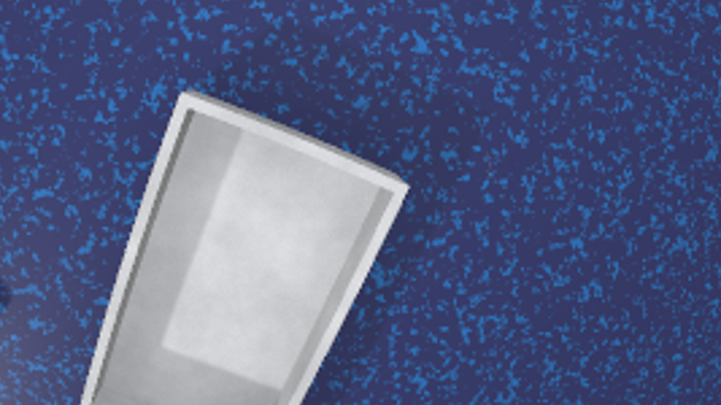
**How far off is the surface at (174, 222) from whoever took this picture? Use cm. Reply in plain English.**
It's roughly 31.7 centimetres from the lens.

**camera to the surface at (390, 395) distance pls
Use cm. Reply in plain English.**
Close to 36.5 centimetres.

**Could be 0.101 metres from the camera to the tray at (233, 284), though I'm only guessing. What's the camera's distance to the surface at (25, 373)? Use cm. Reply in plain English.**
The depth is 32.8 centimetres.

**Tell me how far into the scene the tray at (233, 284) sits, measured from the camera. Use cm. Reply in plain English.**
I'd estimate 33 centimetres.

